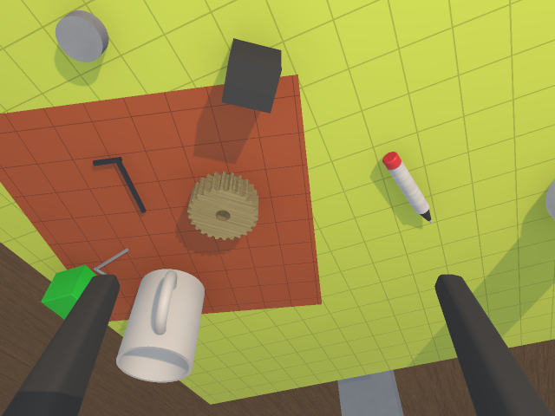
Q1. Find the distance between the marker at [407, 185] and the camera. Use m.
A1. 0.31

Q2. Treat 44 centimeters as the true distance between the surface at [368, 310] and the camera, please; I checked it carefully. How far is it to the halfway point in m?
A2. 0.22

